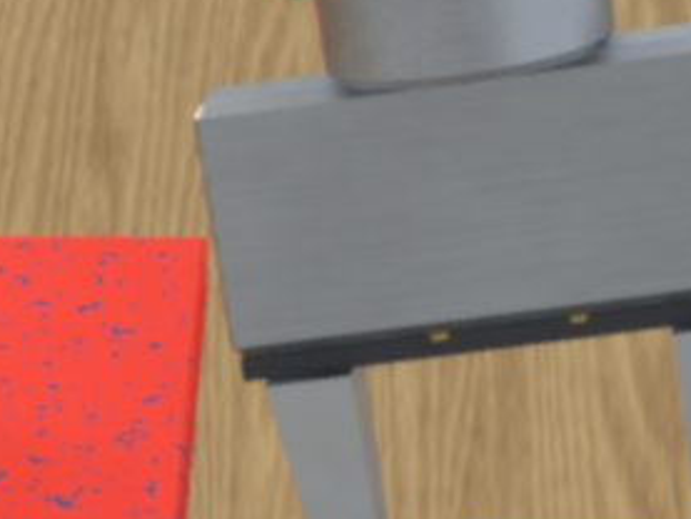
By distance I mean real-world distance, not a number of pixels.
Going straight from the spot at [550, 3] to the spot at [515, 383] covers 103.7 inches.
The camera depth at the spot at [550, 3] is 46.6 inches.
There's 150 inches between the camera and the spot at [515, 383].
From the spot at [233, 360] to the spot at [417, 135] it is 103.8 inches.
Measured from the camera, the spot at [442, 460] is 146.2 inches away.
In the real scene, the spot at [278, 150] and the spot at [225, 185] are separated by 0.6 inches, point to point.
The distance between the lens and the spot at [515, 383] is 150 inches.
